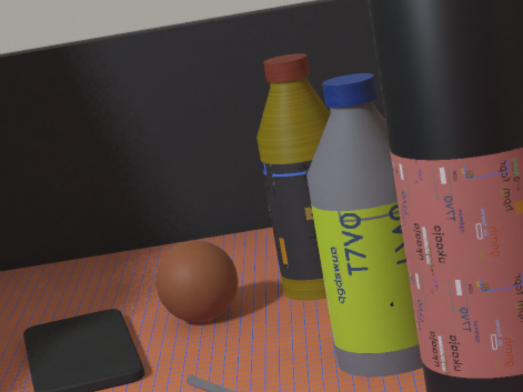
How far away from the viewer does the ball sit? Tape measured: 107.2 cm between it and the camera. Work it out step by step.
Depth ≈ 107.2 cm (your figure)
There's nothing to calculate: the depth is 107.2 cm.
